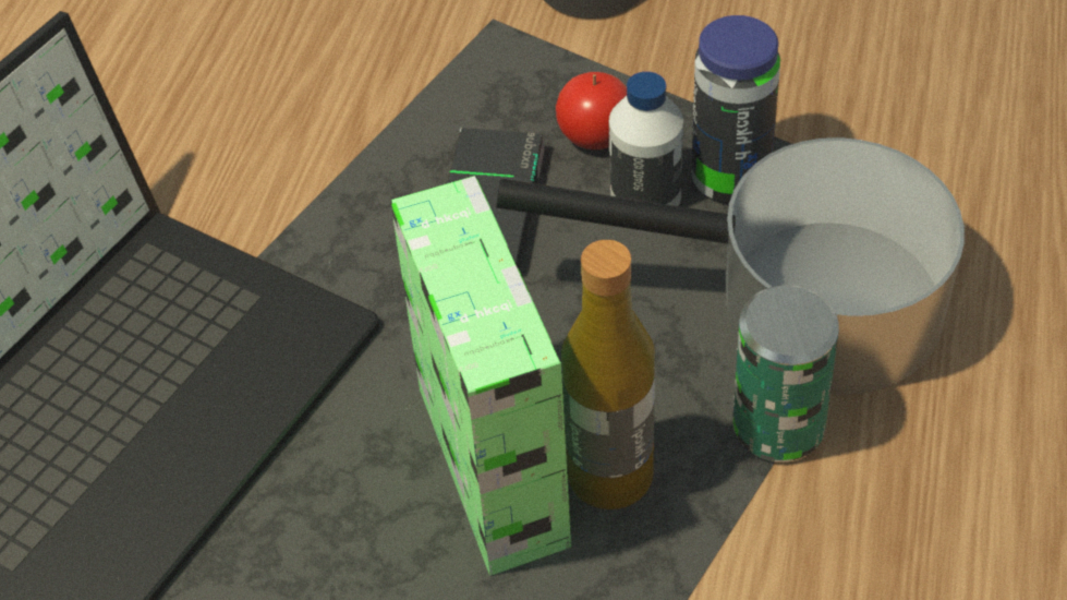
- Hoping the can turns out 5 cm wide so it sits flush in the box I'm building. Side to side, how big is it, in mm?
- About 64 mm.
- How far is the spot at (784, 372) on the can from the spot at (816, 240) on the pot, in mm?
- About 233 mm, straight-line.
